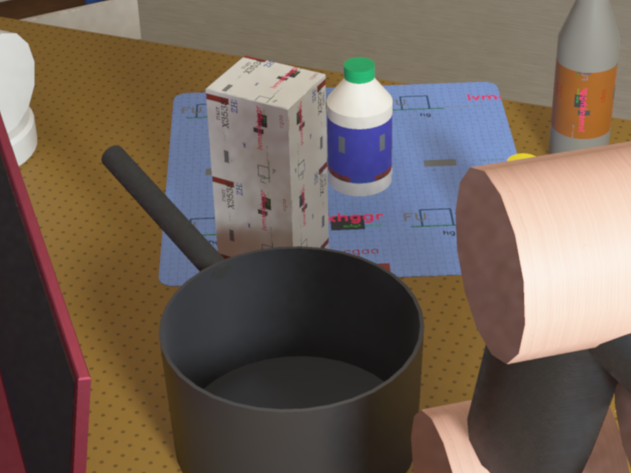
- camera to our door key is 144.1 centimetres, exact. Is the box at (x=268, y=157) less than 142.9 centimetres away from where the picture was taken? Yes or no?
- Yes
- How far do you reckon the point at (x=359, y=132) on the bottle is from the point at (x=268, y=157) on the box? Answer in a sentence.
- Between the point at (x=359, y=132) on the bottle and the point at (x=268, y=157) on the box, the distance is 20.1 centimetres.
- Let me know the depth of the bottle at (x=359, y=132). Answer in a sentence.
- The camera is separated from the bottle at (x=359, y=132) by 139.8 centimetres.
